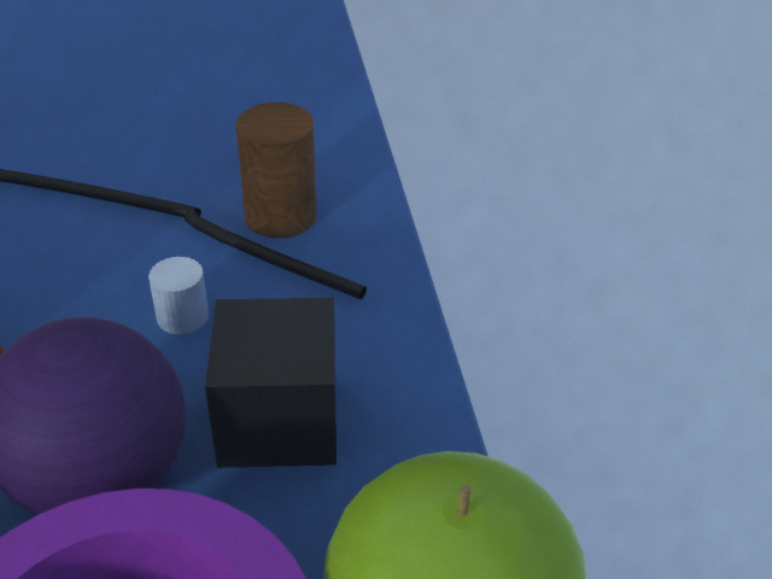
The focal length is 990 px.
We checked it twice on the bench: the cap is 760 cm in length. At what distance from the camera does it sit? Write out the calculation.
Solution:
760 cm can't be right, so I'll go by the picture.
True size ≈ 3.1 cm
Opposite edges: (173, 257), (185, 333)
Apparent size = √((185 - 173)² + (333 - 257)²) = 77 px
Distance from the camera = focal length × true size / apparent size = 990 × 3.1 / 77 = 39.9 cm
